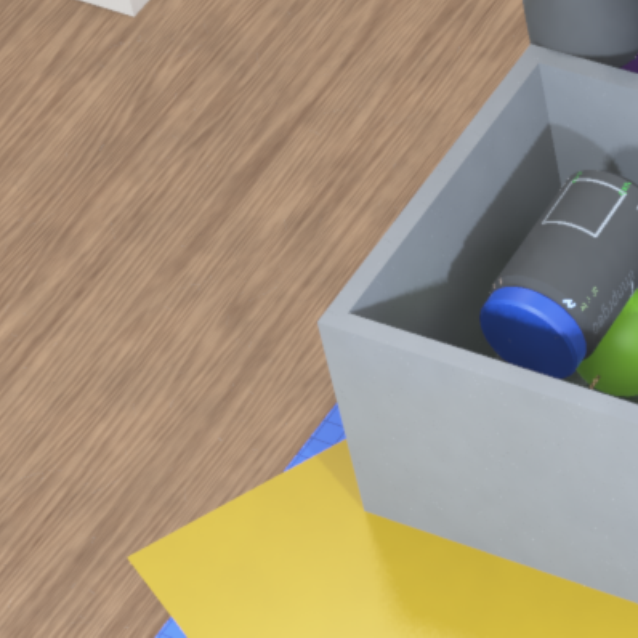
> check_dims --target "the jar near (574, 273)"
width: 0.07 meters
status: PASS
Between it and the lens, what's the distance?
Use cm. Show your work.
Actual span = 7.0 cm, as given
Opposite edges: (524, 239), (622, 309)
Span in the image = sqrt((622 - 524)^2 + (309 - 239)^2) = 120 px
Focal length ≈ 4150 px
Depth = focal length * actual span / span in the image = 4150 * 7.0 / 120 = 242.1 cm
